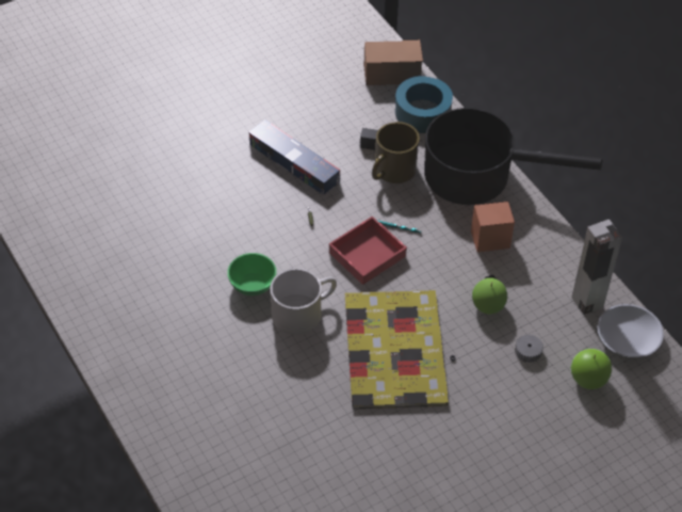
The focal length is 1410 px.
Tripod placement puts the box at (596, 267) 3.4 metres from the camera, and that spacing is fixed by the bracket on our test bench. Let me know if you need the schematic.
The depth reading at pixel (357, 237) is 3.7 metres.
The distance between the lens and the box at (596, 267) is 3.4 metres.
